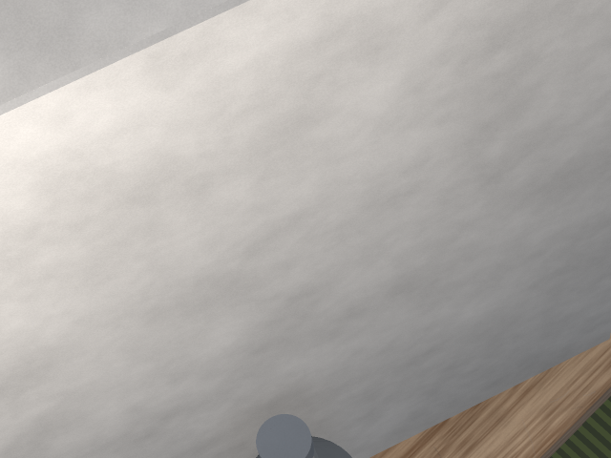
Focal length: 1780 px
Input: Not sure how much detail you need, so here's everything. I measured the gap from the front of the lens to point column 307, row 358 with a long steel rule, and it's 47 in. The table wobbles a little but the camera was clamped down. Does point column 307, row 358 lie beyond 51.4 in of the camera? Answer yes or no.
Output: no
